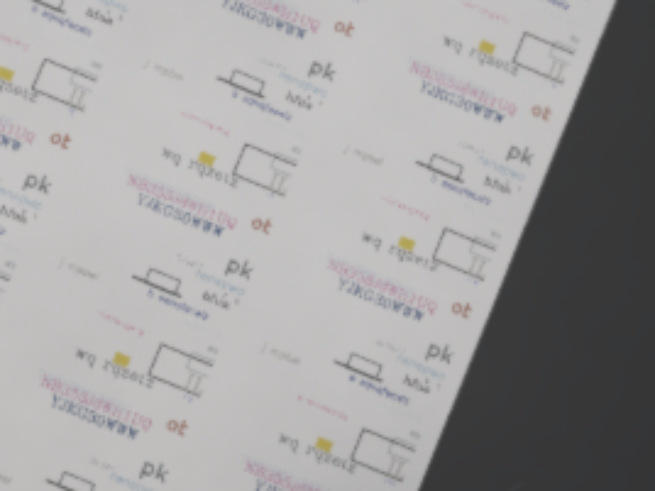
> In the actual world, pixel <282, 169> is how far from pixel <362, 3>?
about 53 millimetres
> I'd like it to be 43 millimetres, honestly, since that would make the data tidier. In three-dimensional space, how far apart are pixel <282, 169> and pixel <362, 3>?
about 53 millimetres
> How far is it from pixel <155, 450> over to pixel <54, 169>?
about 82 millimetres
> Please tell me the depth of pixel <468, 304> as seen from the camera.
about 210 millimetres
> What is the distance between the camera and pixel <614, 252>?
about 221 millimetres
